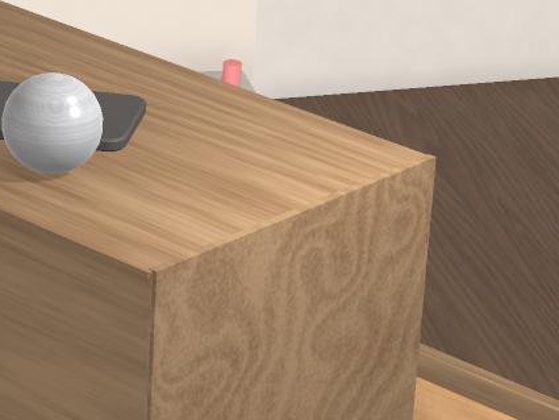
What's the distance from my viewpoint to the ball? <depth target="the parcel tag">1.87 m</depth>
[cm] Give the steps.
Actual span ≈ 5.6 cm
Edge pixels: (1, 123), (101, 123)
Span in the image = 101 − 1 = 100 px
Focal length ≈ 2710 px
Distance = focal length × actual span ÷ span in the image = 2710 × 5.6 ÷ 100 = 151.8 cm
